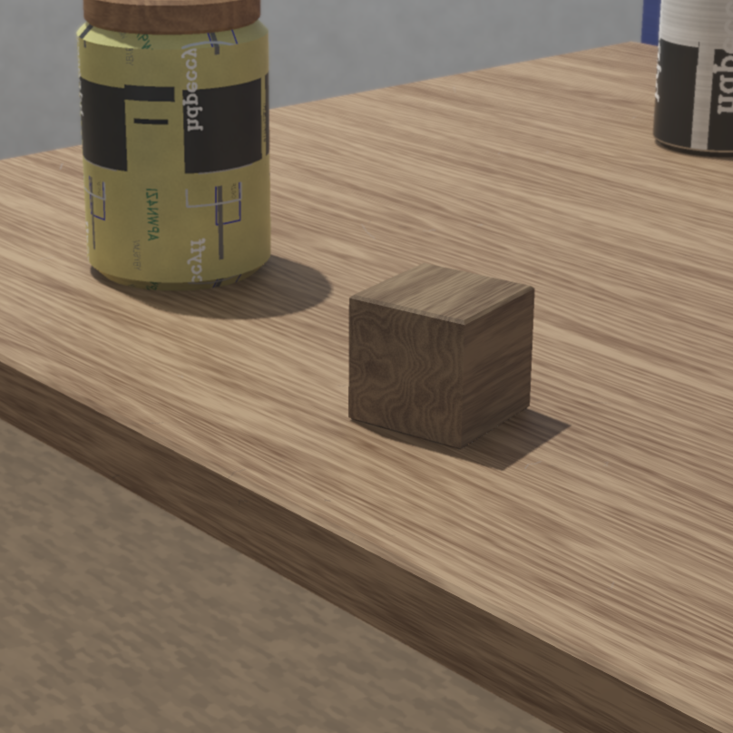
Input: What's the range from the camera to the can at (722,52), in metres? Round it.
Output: 1
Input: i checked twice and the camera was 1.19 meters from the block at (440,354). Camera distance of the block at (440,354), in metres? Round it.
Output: 1.19
